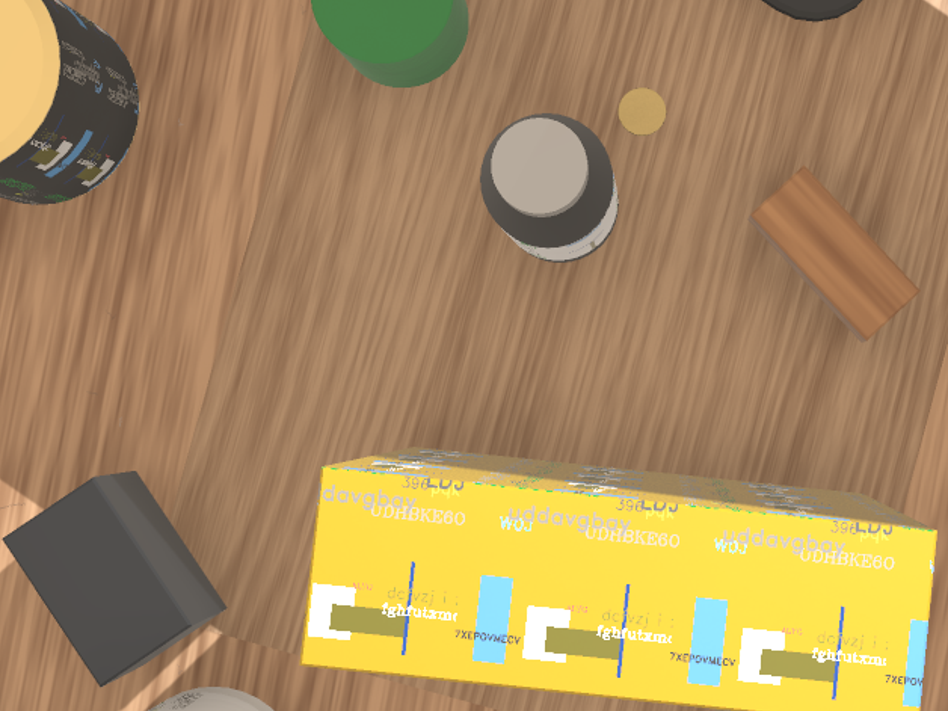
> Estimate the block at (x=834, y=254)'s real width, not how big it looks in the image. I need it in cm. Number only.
2.9
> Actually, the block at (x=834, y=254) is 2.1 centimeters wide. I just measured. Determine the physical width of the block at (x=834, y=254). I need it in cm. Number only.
2.1
